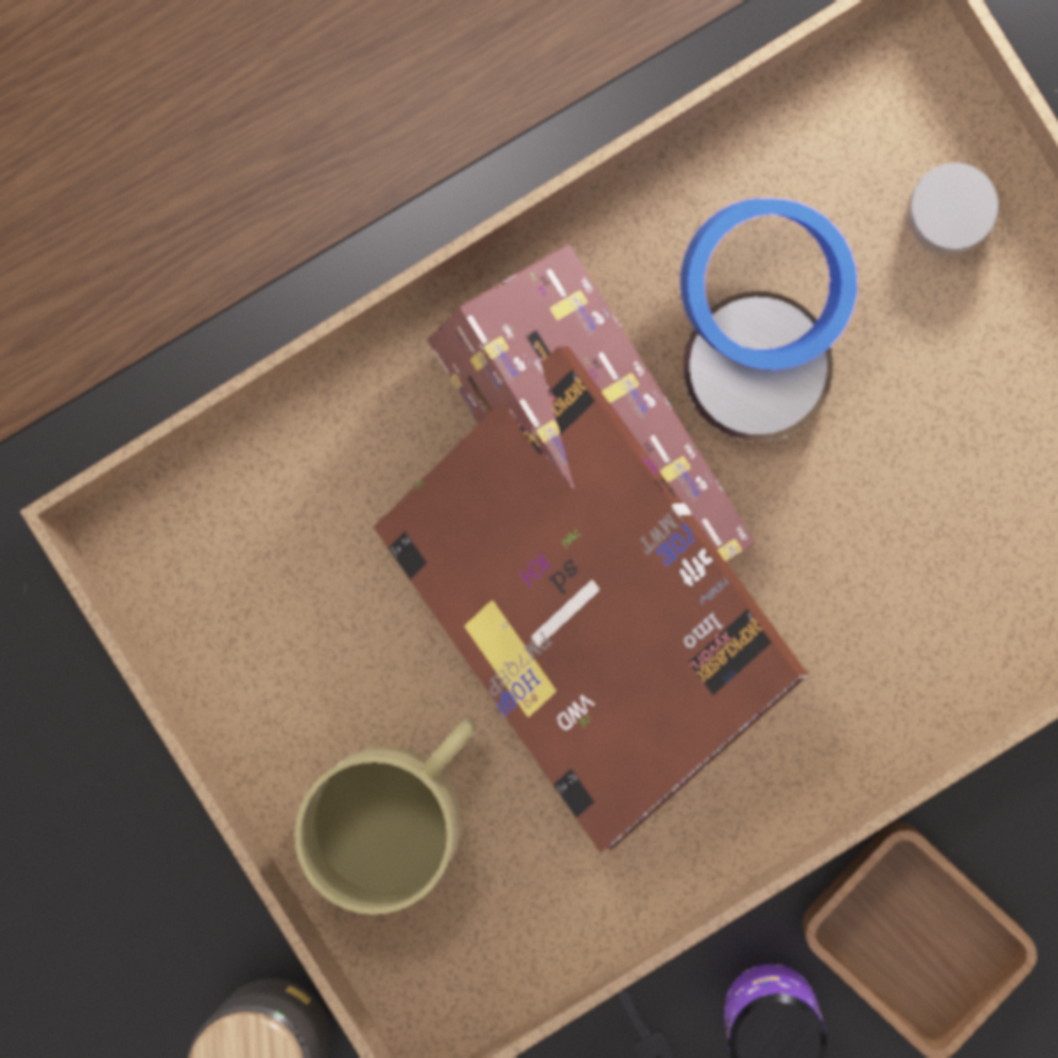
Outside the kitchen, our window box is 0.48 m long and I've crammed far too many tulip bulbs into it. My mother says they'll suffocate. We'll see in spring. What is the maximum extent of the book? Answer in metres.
Looks like 0.23 m.
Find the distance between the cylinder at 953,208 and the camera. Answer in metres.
The cylinder at 953,208 sits about 1.98 m away.
